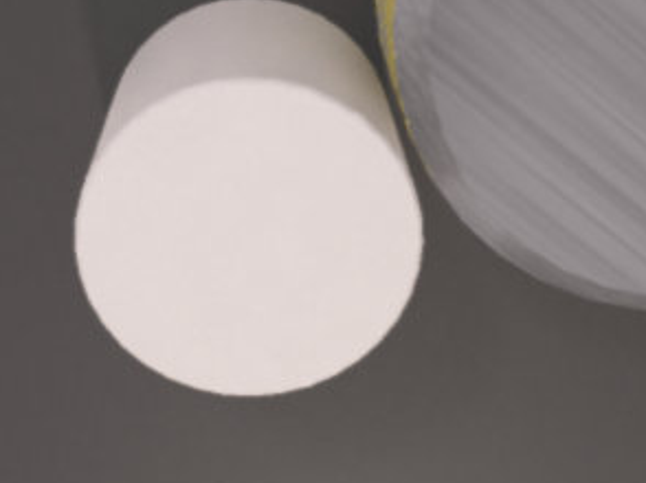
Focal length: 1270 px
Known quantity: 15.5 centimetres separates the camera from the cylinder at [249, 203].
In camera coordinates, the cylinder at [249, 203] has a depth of 15.5 centimetres.
